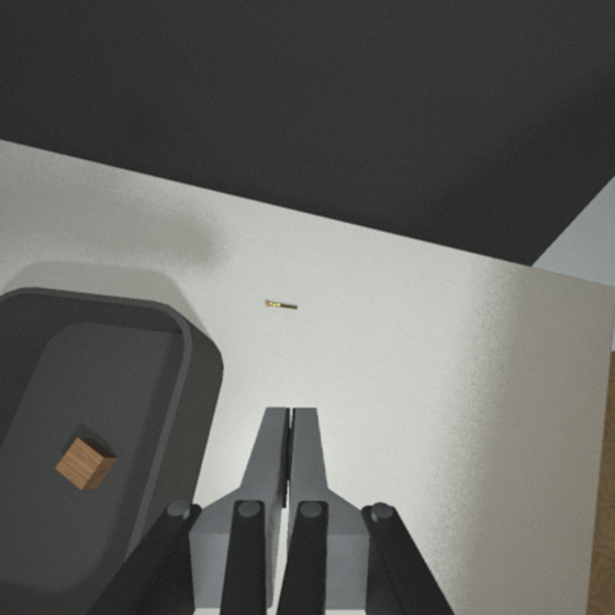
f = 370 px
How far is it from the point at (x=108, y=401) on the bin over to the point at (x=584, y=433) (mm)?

439

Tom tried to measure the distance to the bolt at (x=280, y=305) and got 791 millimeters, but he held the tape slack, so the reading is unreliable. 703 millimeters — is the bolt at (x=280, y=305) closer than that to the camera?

yes

